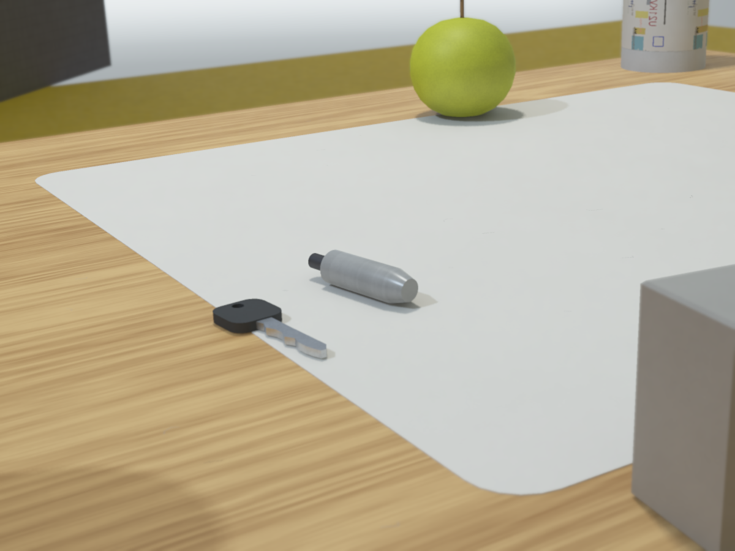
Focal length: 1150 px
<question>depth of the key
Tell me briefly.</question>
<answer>35.2 centimetres or so.</answer>
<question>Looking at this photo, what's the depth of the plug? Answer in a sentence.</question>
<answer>The plug sits about 37.2 centimetres away.</answer>
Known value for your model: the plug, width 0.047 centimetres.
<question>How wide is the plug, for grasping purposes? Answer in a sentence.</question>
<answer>It looks closer to 1.1 centimetres, so I'd double-check that 0.047 centimetres.</answer>
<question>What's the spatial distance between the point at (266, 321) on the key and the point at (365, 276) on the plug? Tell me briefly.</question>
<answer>Straight line: 3.9 centimetres.</answer>
